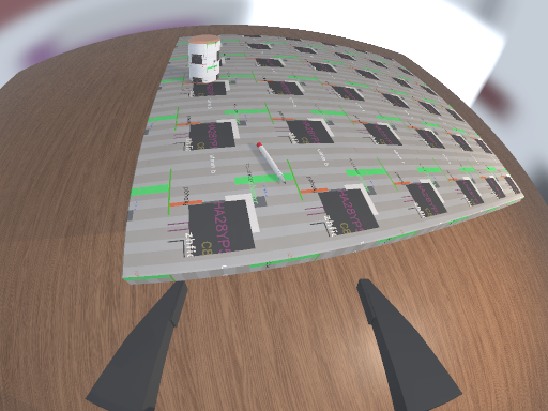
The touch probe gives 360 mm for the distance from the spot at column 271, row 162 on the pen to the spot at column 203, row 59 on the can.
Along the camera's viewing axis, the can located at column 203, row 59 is 506 mm out.
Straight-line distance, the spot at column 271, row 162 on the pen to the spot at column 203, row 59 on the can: 360 mm.
